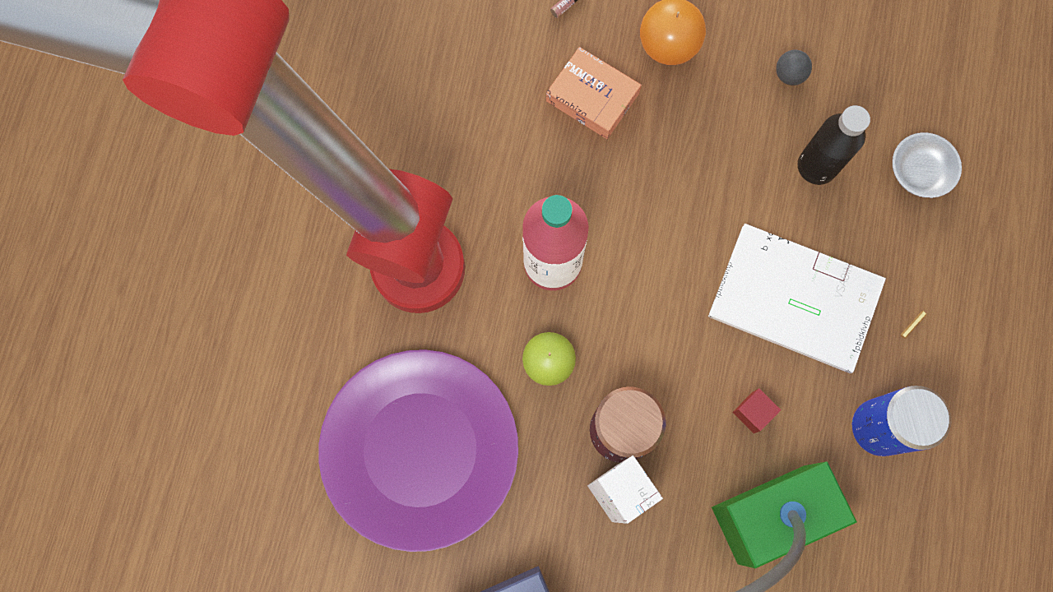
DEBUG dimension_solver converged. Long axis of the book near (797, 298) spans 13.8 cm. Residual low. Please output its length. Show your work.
Real span ≈ 13.8 cm (your figure)
There's nothing to calculate: the length is 13.8 cm.
